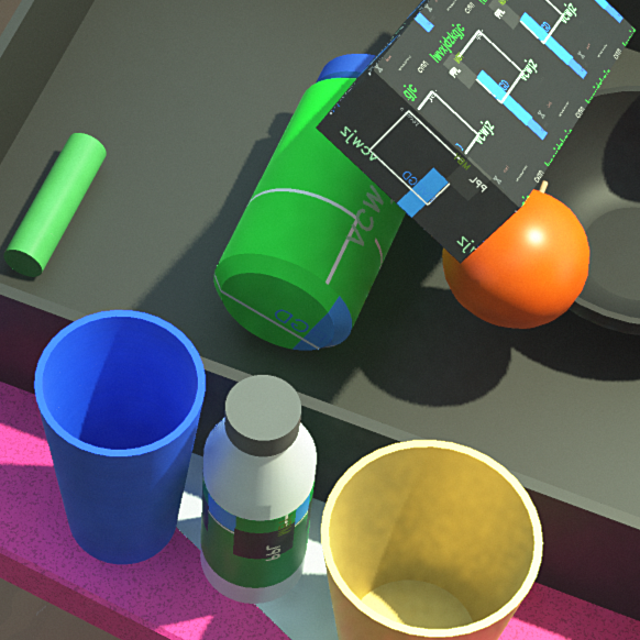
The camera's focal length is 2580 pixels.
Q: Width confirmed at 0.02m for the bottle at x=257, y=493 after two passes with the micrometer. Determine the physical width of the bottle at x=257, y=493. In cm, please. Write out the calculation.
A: Actual size = 2.0 cm (given)
No estimate is needed, so the answer is 2.0 cm.
